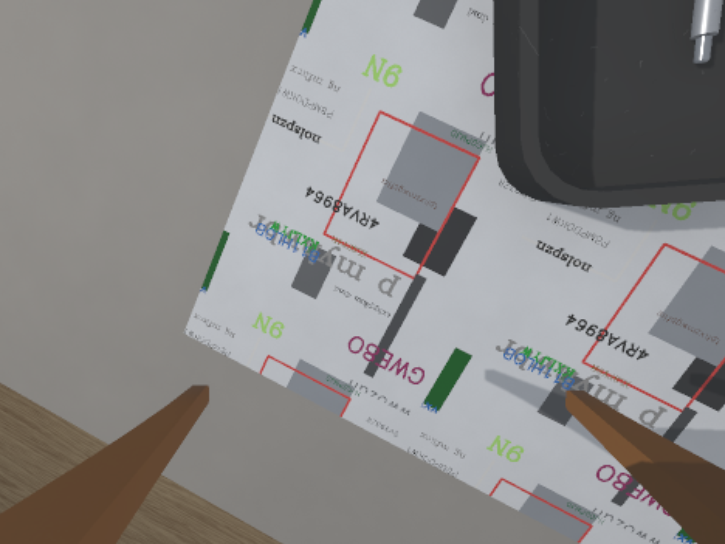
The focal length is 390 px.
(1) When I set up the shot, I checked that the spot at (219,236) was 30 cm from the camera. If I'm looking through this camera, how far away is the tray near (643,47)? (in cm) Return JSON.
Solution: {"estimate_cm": 23.7}
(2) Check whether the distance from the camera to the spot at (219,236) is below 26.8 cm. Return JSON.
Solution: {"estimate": false}
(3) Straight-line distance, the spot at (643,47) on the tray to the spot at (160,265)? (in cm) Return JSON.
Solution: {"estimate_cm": 36.4}
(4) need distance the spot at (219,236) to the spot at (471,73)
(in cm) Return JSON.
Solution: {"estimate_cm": 21.4}
